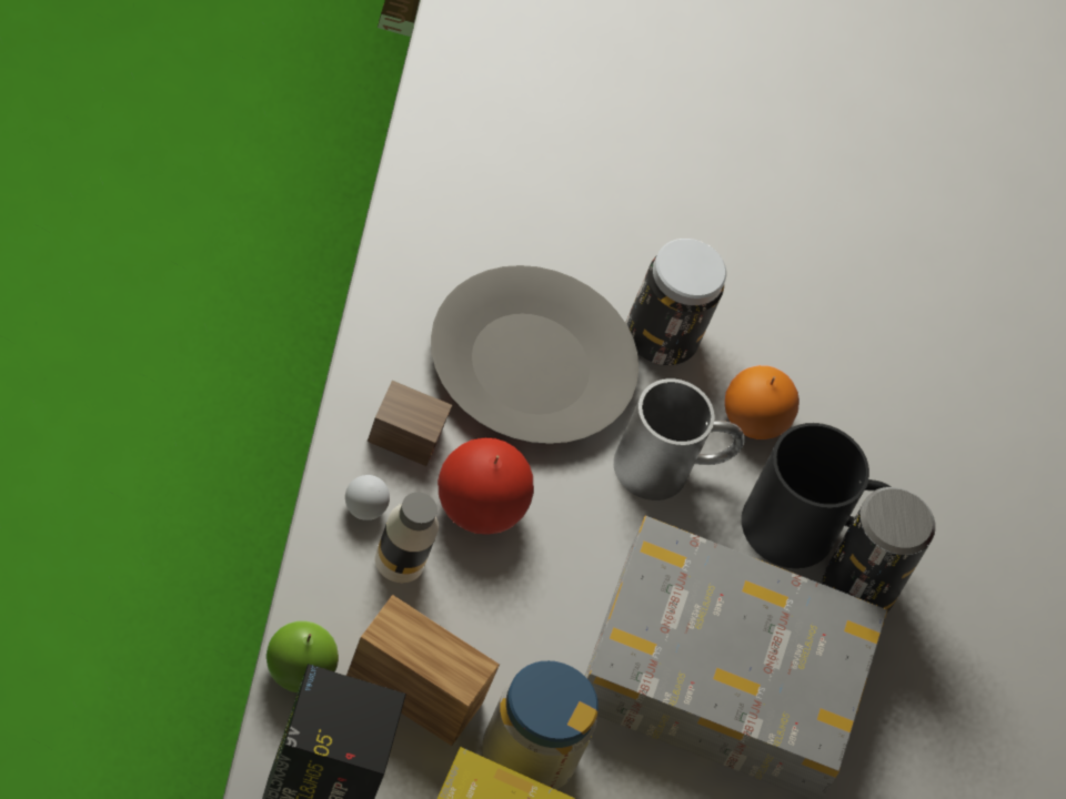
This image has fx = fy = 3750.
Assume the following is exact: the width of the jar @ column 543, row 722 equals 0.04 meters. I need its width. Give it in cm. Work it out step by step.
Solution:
Actual span ≈ 4.0 cm (given)
Answer: 4.0 cm
